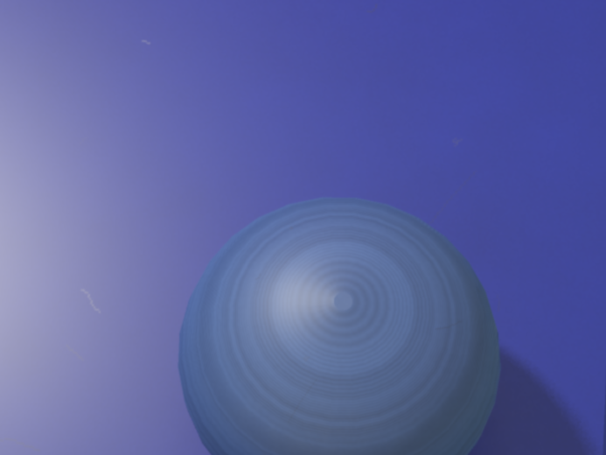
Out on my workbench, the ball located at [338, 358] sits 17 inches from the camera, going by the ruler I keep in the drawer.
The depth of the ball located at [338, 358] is 17 inches.
